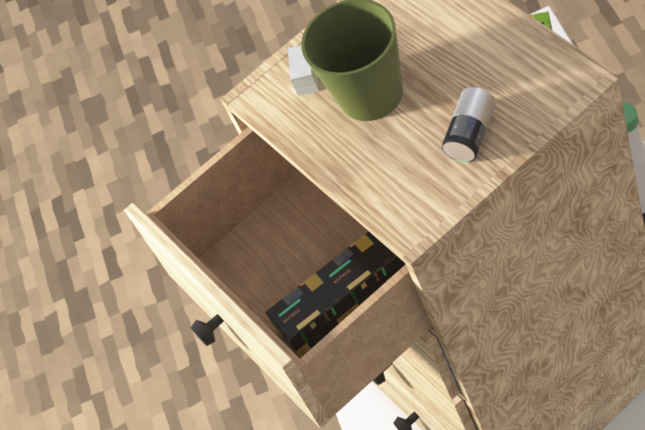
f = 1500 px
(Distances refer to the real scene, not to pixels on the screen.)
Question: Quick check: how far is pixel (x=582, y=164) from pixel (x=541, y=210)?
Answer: 0.06 m.

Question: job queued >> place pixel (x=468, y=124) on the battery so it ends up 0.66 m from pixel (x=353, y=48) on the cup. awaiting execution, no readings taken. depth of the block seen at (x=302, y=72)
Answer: 1.44 m.

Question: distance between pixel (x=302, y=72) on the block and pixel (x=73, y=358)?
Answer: 1.86 m.

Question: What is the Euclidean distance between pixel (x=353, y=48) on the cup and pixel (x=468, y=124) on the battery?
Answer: 0.15 m.

